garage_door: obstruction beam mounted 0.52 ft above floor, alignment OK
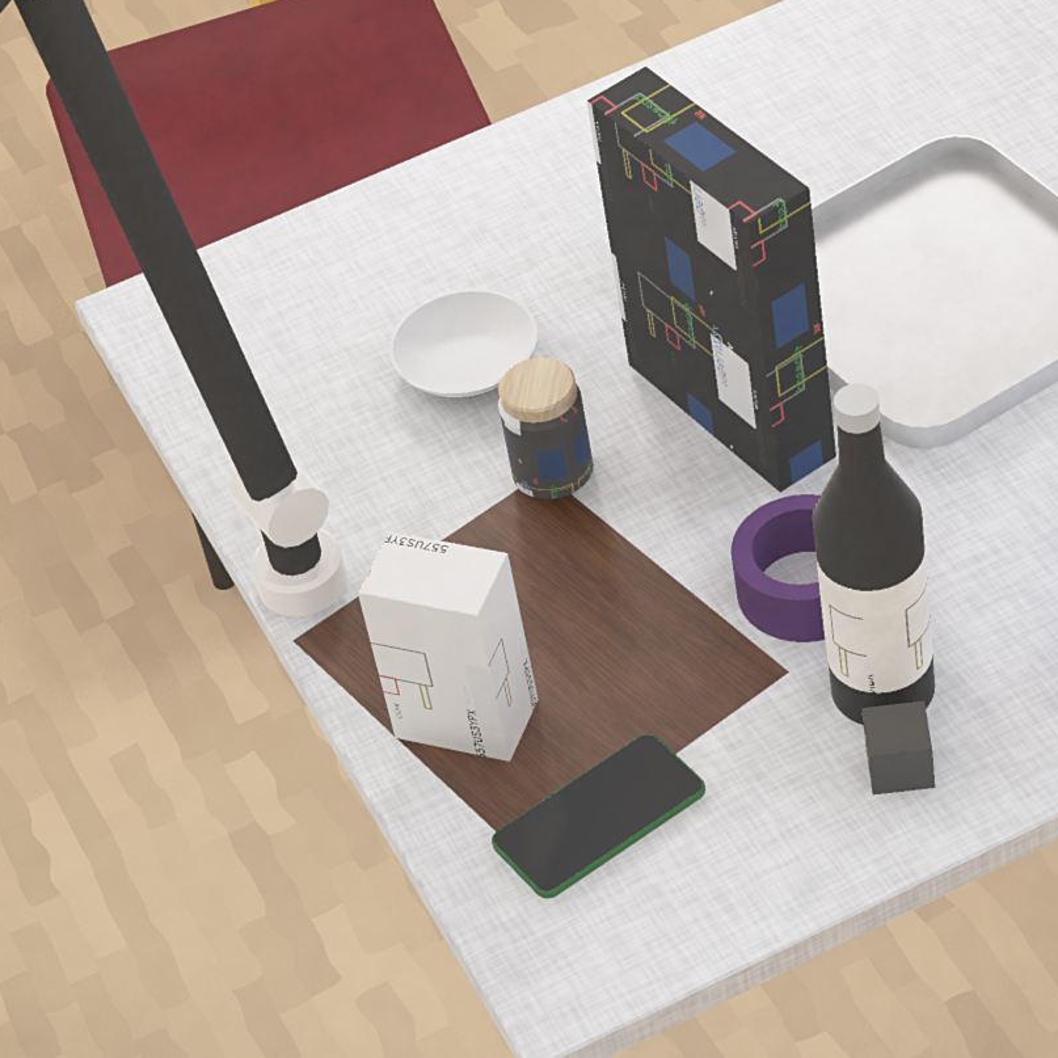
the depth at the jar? about 8.4 ft
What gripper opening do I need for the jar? about 0.2 ft
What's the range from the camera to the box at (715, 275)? about 8.1 ft
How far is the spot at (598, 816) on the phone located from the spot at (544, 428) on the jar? about 1.1 ft
